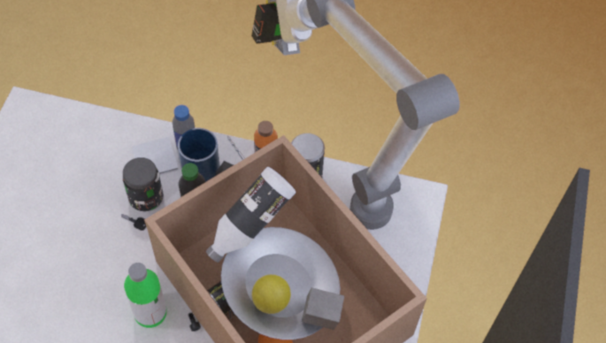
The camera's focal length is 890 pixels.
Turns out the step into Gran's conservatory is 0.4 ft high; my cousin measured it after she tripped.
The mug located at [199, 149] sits 5.9 ft from the camera.
